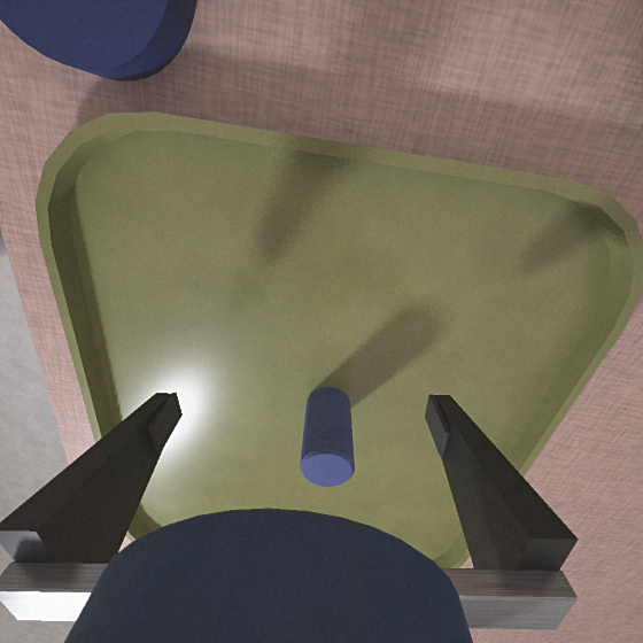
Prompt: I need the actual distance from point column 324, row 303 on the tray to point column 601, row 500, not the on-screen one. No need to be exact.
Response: About 25 cm.

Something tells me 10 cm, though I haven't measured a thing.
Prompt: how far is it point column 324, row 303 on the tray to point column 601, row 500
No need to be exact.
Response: About 25 cm.

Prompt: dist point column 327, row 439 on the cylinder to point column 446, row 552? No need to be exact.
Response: About 20 cm.

